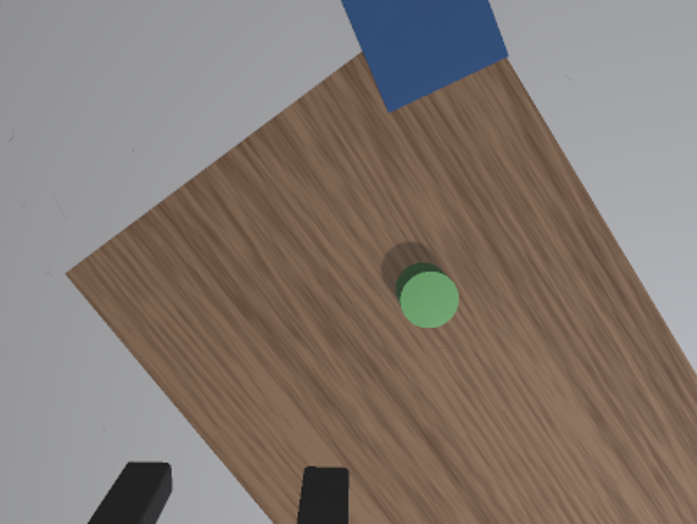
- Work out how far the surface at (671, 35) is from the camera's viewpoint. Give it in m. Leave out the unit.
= 0.37
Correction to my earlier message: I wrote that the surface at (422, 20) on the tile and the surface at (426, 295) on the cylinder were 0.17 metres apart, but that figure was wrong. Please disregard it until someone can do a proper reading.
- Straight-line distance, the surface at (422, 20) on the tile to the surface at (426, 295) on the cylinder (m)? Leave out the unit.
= 0.186
